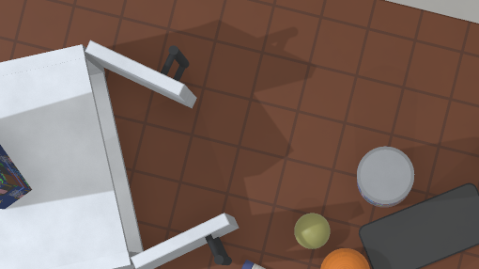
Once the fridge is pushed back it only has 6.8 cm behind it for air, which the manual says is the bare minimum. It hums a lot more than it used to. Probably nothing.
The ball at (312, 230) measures 4 cm across.
